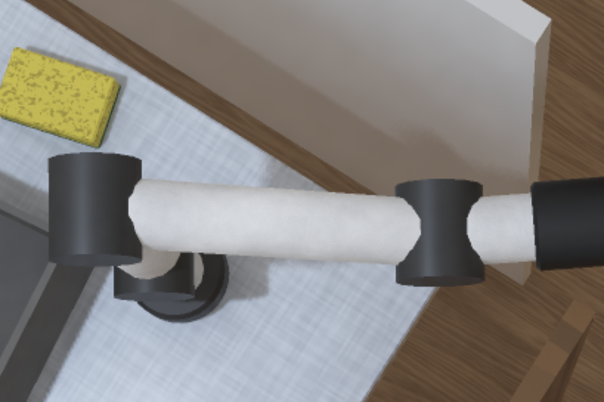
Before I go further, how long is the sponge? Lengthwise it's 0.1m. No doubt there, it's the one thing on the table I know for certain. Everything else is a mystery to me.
0.1m
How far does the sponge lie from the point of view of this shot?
about 1.81m
